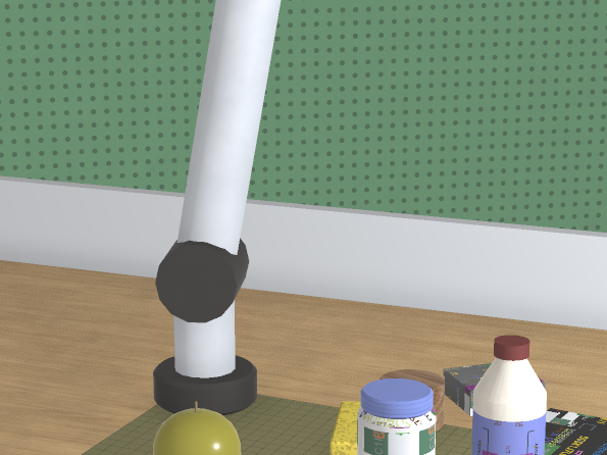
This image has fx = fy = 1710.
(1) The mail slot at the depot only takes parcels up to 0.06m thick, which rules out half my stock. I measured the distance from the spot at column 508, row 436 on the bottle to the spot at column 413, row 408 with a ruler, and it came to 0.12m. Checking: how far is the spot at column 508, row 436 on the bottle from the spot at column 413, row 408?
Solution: Based on your figure, 0.12m.
